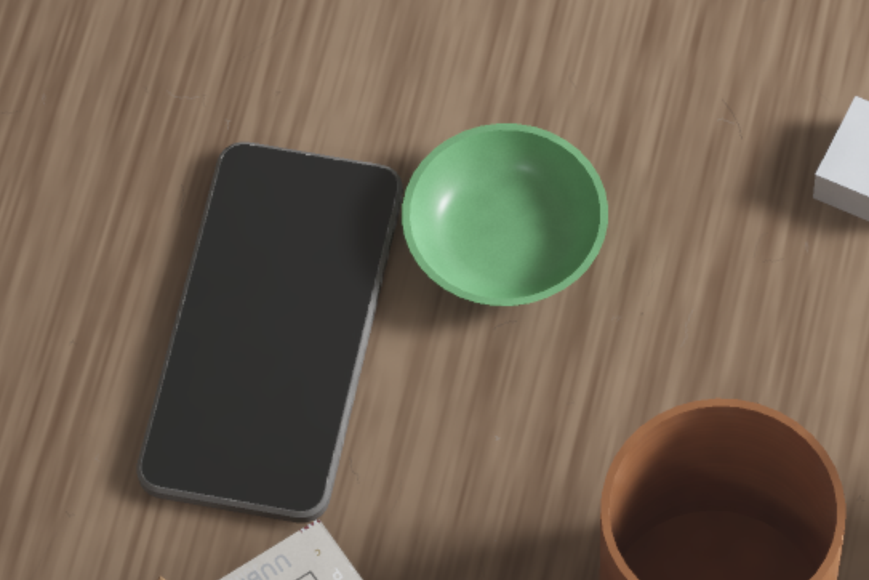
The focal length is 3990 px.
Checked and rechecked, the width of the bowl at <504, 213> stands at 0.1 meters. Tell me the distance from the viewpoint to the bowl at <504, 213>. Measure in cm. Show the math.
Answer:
True size ~ 10.0 cm (as stated)
Endpoints: (402, 214), (607, 214)
Apparent size = 607 - 402 = 205 px
Depth = focal length * true size / apparent size = 3990 * 10.0 / 205 = 194.6 cm
